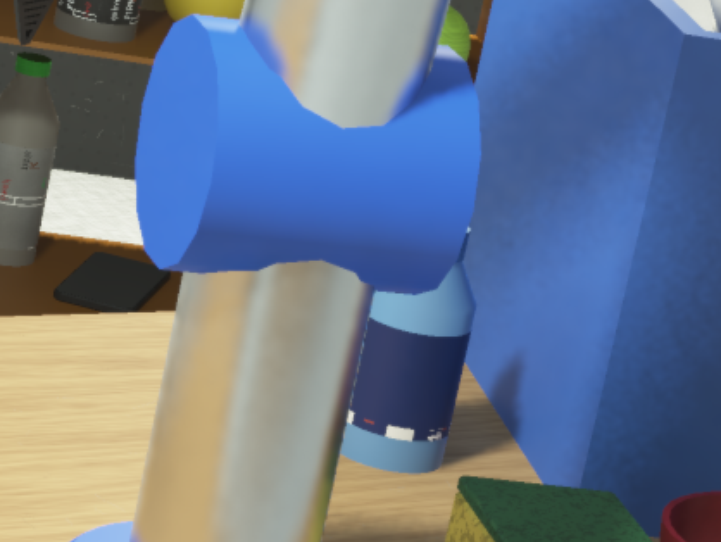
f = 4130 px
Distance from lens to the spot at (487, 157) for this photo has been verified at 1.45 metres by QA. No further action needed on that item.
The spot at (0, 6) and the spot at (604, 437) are 1.29 metres apart.
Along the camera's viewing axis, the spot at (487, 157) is 1.45 metres out.
